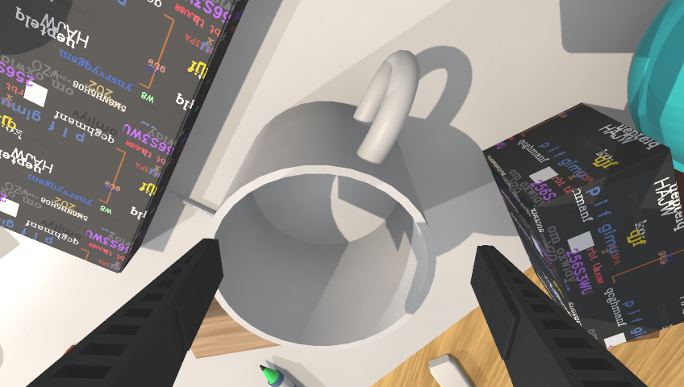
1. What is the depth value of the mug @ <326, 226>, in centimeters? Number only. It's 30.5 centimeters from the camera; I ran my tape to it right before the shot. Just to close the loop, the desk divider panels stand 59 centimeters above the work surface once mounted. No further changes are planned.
30.5
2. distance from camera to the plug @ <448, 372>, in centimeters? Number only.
37.9
